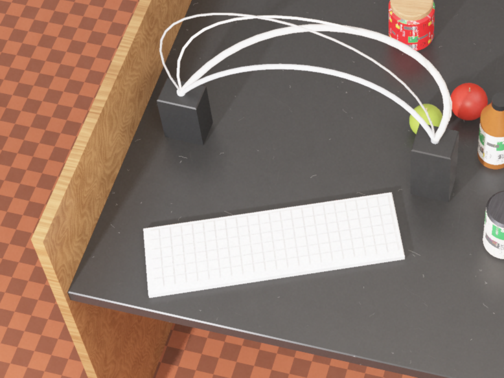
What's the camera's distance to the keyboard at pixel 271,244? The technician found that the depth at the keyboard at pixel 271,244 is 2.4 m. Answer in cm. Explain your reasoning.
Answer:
Depth = 240.0 cm, as given
No estimate is needed, so the answer is 240.0 cm.
